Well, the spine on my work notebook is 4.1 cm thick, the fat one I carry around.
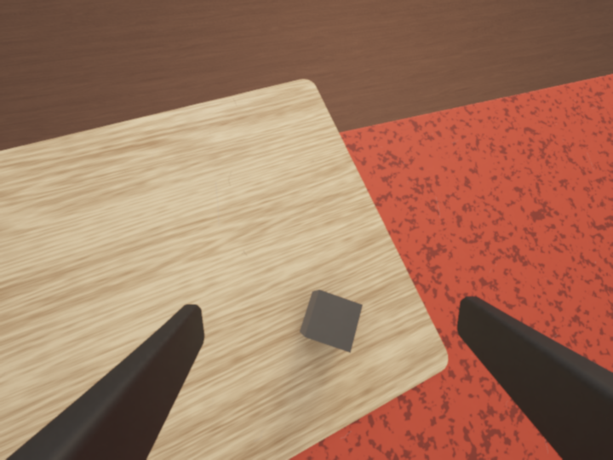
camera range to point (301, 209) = 22.6 cm
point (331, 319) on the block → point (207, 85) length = 143.5 cm
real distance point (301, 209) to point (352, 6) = 188.2 cm
